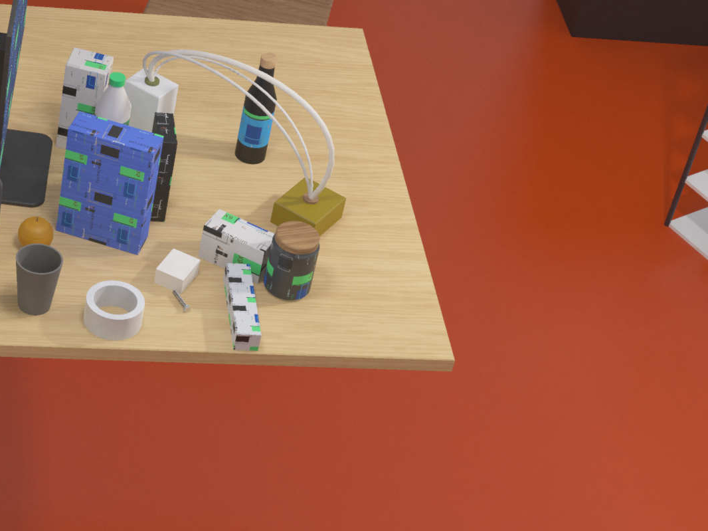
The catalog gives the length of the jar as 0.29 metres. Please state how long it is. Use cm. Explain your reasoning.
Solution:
Actual size = 29.0 cm (your figure)
No estimate is needed, so the answer is 29.0 cm.
